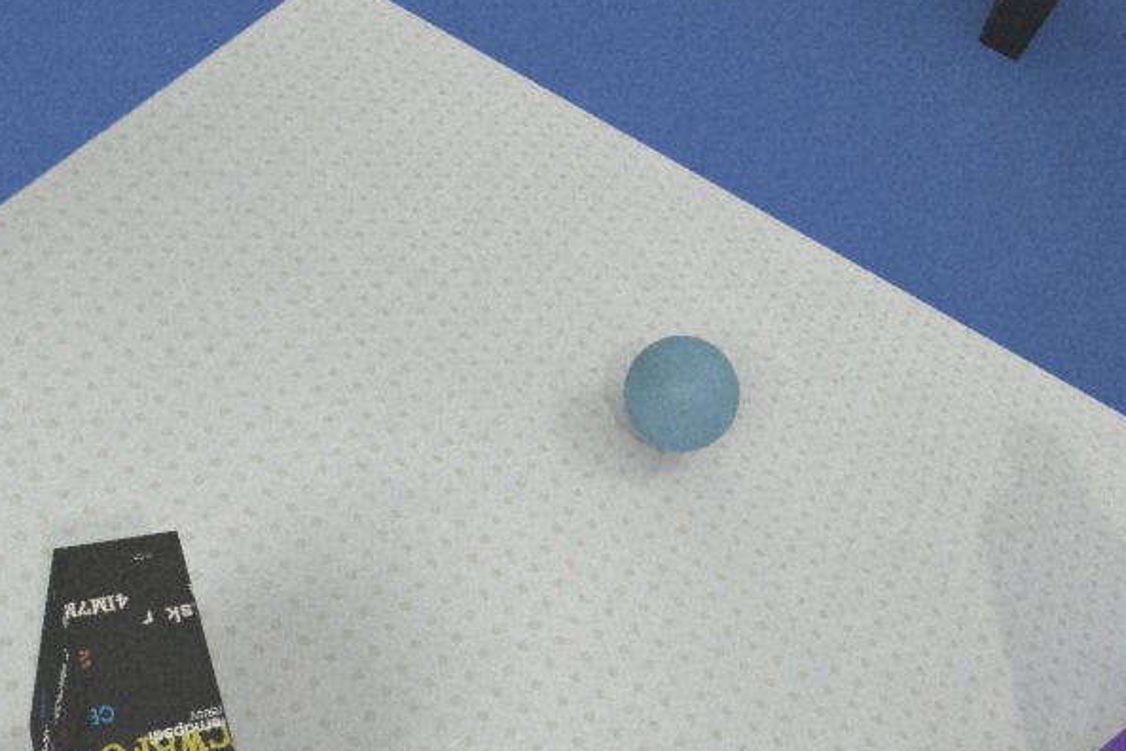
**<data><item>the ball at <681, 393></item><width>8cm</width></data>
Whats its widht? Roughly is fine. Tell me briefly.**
The ball at <681, 393> has a width of 8cm.

